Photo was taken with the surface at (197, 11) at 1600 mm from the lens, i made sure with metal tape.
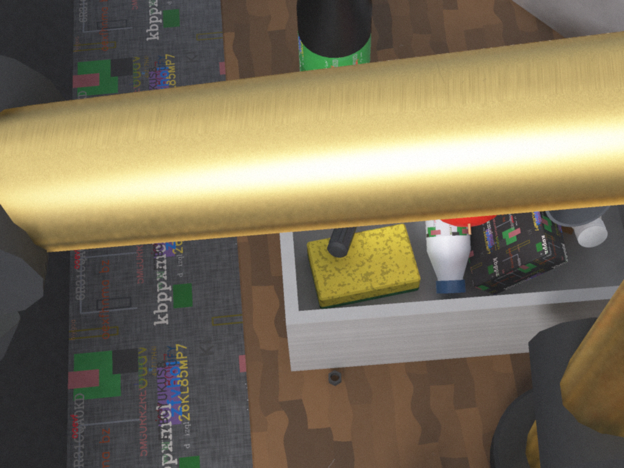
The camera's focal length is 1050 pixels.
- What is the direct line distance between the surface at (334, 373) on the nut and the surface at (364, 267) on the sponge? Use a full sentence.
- The straight-line distance between the surface at (334, 373) on the nut and the surface at (364, 267) on the sponge is 85 mm.
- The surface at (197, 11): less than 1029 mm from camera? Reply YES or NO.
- NO.
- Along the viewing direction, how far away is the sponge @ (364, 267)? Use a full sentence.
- The distance from the camera to the sponge @ (364, 267) is 805 mm.
